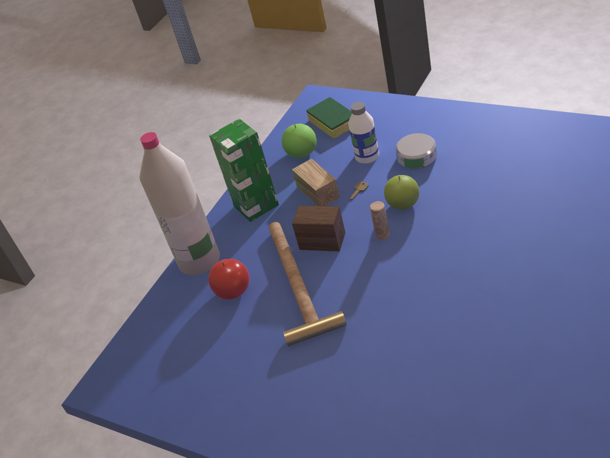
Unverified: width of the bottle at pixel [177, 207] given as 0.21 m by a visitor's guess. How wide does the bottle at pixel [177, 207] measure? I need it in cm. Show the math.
Depth ~ 151.1 cm
Edges: (154, 212), (196, 193)
Span in pixels = sqrt((196 - 154)**2 + (212 - 193)**2) = 46 px
Focal length ~ 810 px
True span = depth * span in pixels / focal length = 151.1 * 46 / 810 = 8.6 cm
